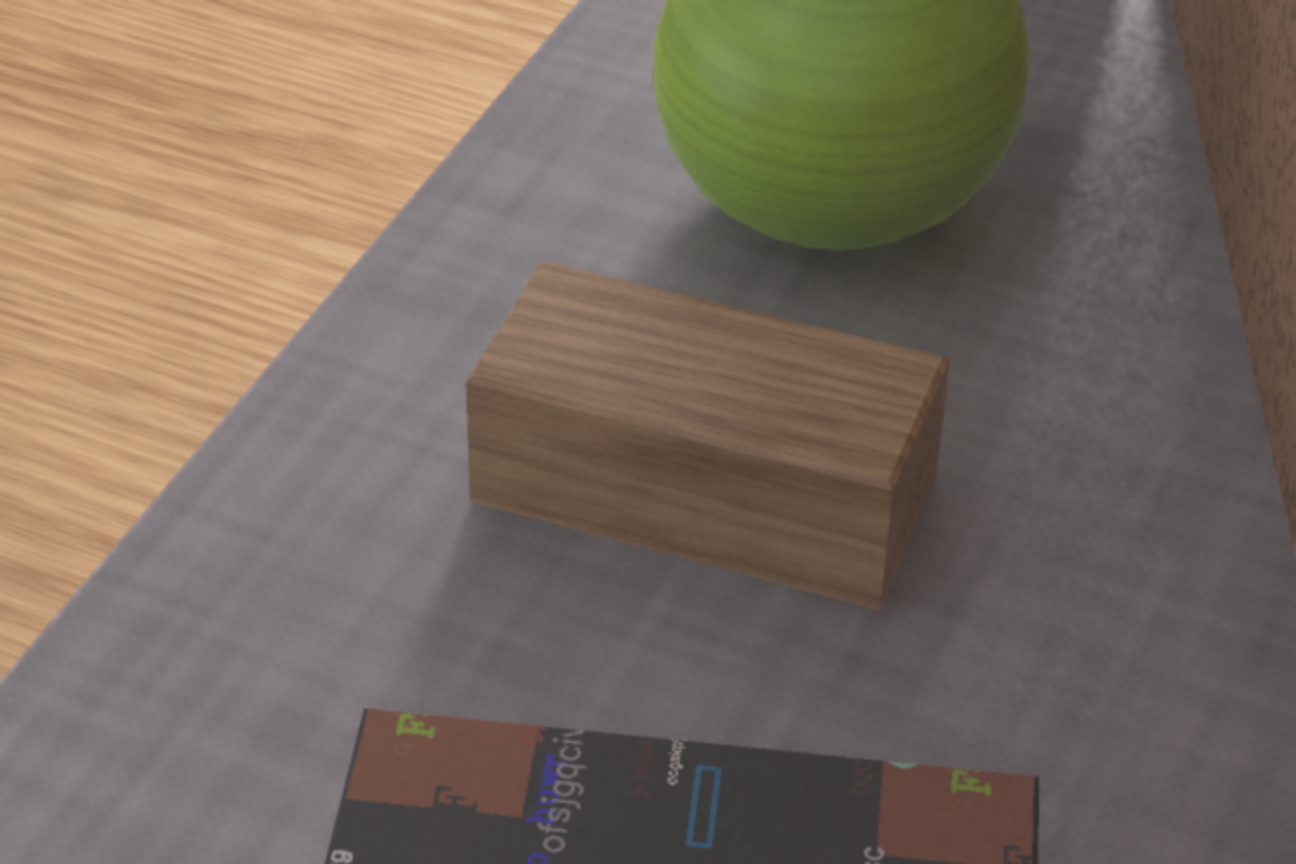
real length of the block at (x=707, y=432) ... 0.07 metres
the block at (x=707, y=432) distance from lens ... 0.41 metres
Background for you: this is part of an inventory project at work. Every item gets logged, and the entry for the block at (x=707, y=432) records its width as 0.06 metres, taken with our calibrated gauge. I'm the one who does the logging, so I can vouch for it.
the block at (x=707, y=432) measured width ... 0.06 metres
